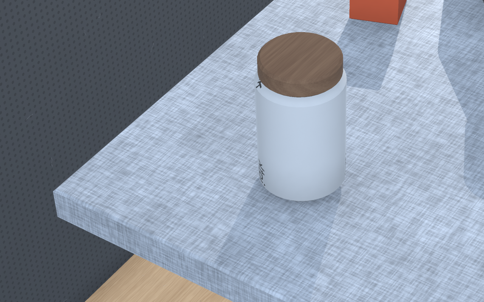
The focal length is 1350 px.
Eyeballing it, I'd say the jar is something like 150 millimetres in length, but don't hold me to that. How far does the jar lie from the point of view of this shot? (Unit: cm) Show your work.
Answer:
Real size ≈ 12.2 cm
Opposite edges: (300, 32), (300, 201)
Size in the image = 201 - 32 = 169 px
Distance = focal length · real size / size in the image = 1350 · 12.2 / 169 = 97.5 cm
